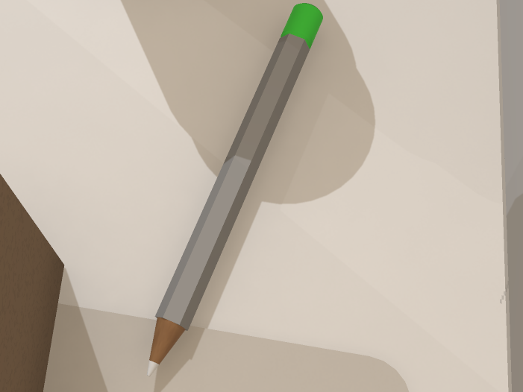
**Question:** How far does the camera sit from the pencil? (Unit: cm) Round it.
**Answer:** 22 cm

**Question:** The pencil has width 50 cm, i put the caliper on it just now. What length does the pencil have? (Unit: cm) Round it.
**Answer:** 13 cm

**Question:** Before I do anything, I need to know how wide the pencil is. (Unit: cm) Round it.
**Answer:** I think there's been a mix-up: it looks like 1 cm, not 50 cm.

